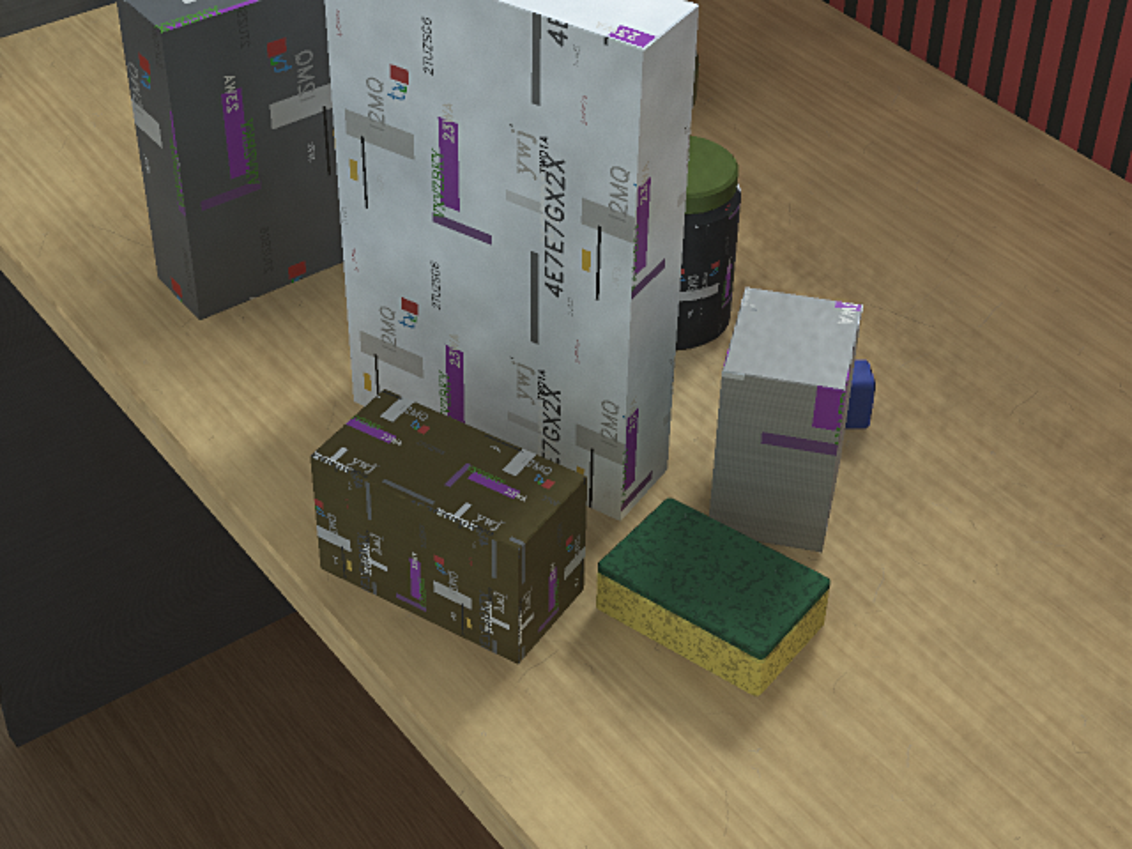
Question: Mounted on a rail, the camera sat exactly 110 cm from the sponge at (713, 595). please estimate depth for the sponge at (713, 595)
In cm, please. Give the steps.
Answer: Distance from the camera = 110.0 cm (given)
So the depth is 110.0 cm.
